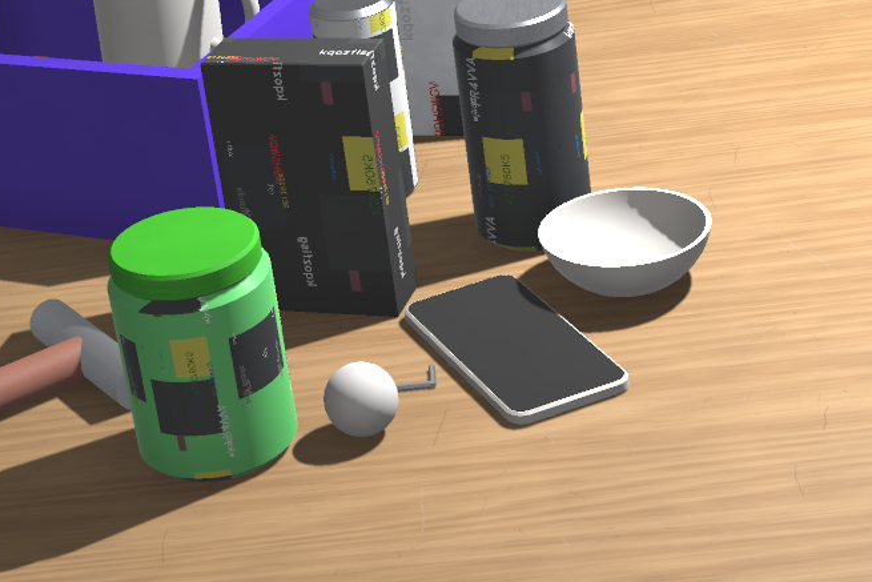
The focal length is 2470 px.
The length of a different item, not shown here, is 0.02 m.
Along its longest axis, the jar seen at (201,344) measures 0.14 m.
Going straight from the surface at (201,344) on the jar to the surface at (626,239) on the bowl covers 0.32 m.
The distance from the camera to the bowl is 1.45 m.
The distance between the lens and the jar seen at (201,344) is 1.26 m.
